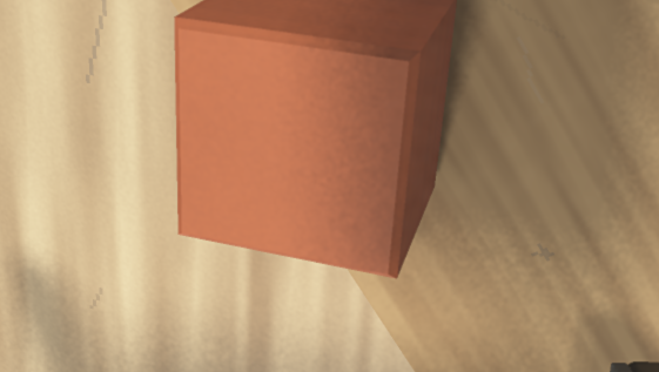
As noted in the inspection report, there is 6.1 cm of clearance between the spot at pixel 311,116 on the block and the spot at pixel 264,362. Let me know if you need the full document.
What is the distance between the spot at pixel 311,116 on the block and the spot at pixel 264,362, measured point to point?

The Euclidean distance from the spot at pixel 311,116 on the block to the spot at pixel 264,362 measures 6.1 cm.

